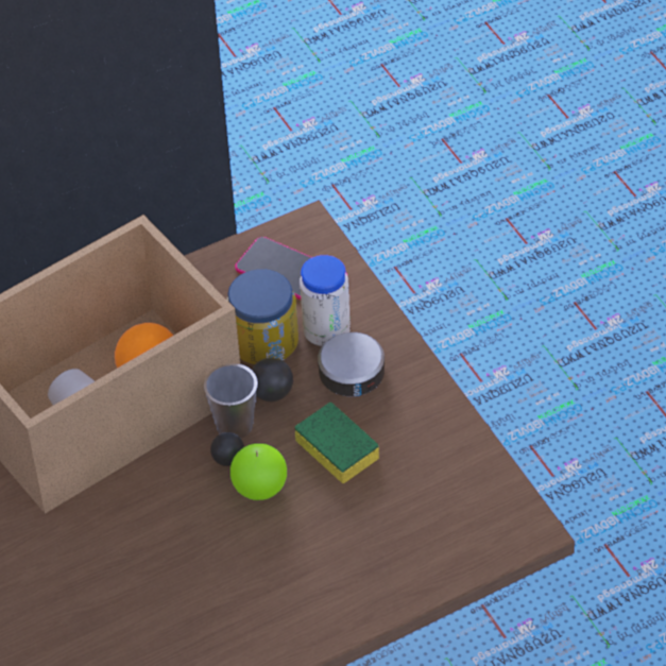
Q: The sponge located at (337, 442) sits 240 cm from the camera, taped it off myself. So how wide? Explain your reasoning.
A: Distance = 240.0 cm (from the question)
Endpoints: (318, 461), (354, 423)
Size in pixels = sqrt((354 - 318)^2 + (461 - 423)^2) = 52 px
Focal length ≈ 2540 px
Real size = distance * size in pixels / focal length = 240.0 * 52 / 2540 = 4.9 cm
